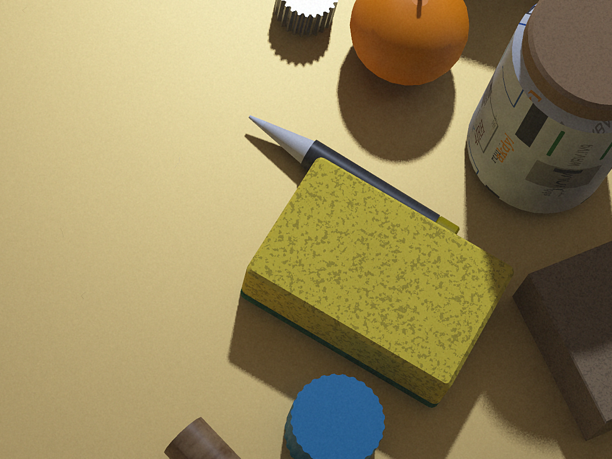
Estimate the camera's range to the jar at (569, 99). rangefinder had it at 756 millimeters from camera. 756 millimeters
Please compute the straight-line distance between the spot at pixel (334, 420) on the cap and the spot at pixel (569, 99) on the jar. About 188 millimeters
